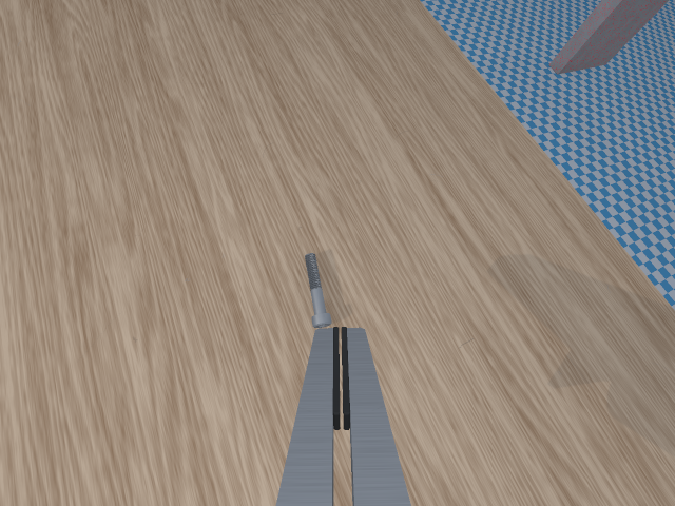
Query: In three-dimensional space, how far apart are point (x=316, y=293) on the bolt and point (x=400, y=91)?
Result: Approximately 237mm
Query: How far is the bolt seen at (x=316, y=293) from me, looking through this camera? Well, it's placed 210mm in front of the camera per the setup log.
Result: 210mm
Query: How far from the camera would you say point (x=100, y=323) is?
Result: Approximately 189mm
